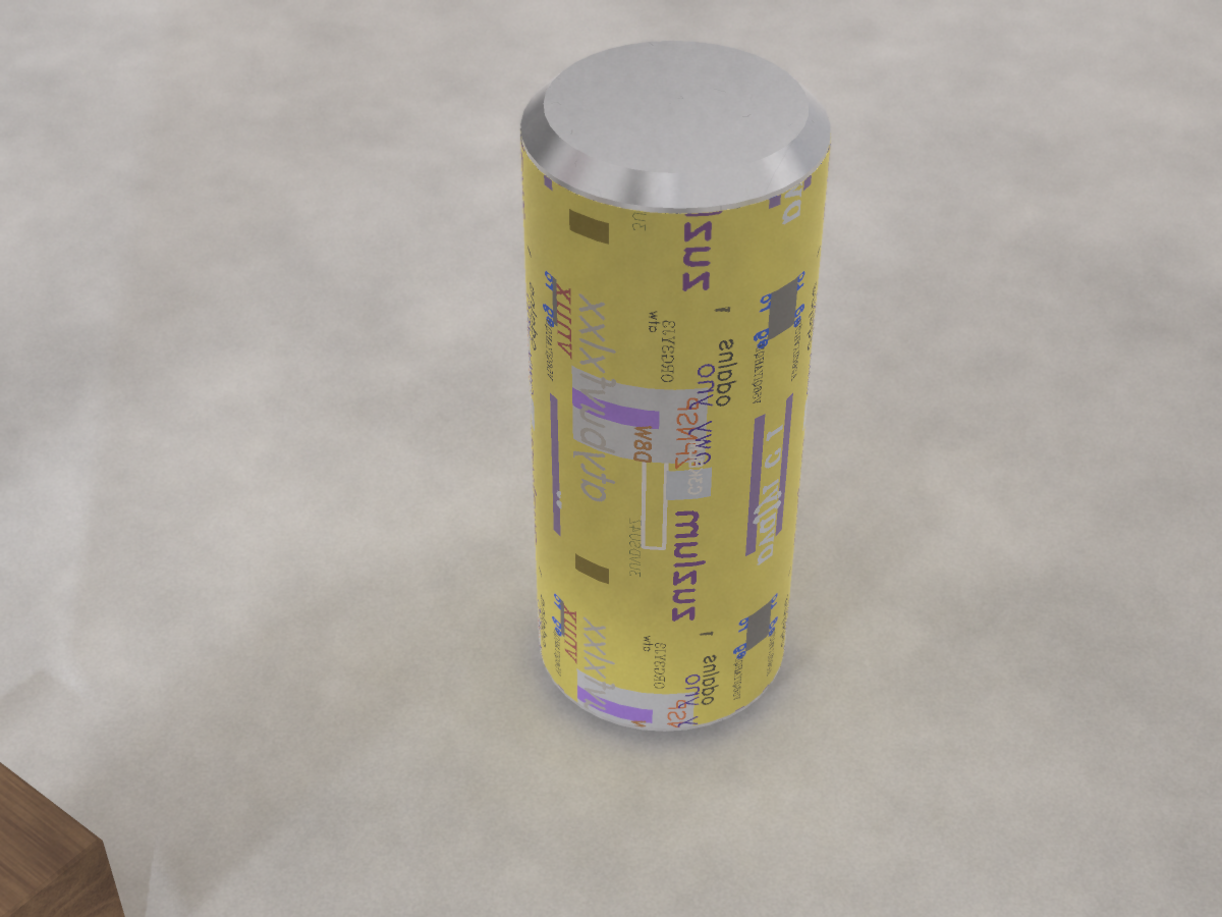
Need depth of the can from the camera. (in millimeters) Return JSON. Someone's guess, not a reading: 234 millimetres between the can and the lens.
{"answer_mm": 309}
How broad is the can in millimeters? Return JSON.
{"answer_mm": 51}
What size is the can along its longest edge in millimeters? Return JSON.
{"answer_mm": 138}
